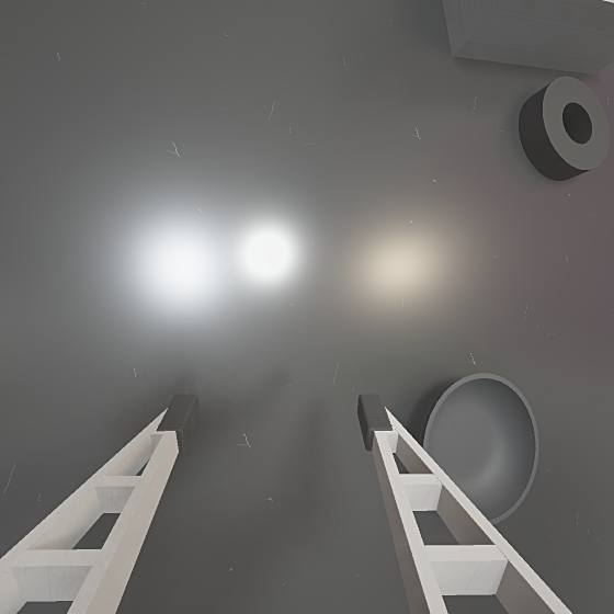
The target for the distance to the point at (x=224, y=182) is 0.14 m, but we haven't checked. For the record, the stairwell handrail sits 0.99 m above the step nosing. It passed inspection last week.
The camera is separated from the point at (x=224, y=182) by 0.19 m.
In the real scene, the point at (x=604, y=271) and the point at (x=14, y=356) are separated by 0.4 m, point to point.
